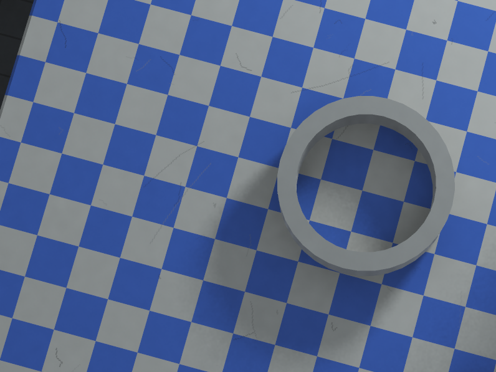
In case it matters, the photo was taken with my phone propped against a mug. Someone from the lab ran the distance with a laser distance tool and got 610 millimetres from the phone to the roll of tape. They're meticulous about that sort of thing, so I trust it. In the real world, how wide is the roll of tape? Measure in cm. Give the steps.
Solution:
Distance from the camera ~ 61.0 cm (your figure)
Edge pixels: (277, 186), (454, 186)
Size in pixels = 454 - 277 = 177 px
Focal length ~ 1560 px
Physical size = distance from the camera * size in pixels / focal length = 61.0 * 177 / 1560 = 6.9 cm
